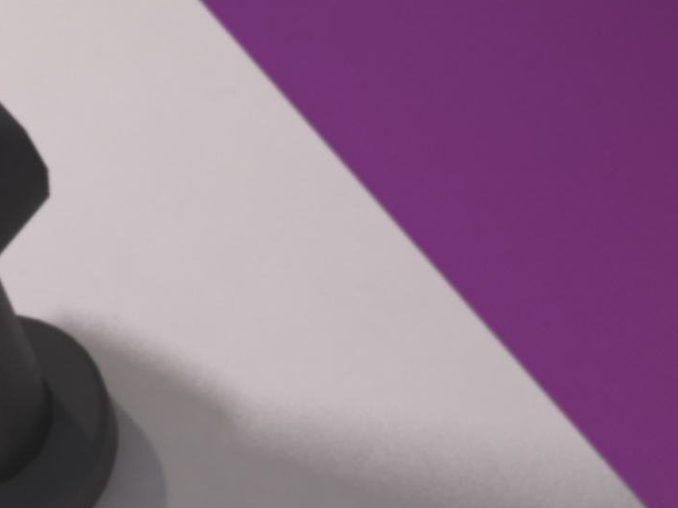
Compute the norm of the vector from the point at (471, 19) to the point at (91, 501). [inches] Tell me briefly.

62 inches or so.

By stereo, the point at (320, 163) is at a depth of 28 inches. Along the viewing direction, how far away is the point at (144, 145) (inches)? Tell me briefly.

28 inches.

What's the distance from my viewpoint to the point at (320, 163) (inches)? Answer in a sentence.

The stated value is 28 inches.

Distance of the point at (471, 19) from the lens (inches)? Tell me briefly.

81 inches from the camera.

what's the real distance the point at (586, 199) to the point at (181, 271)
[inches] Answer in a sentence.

I get 50 inches.

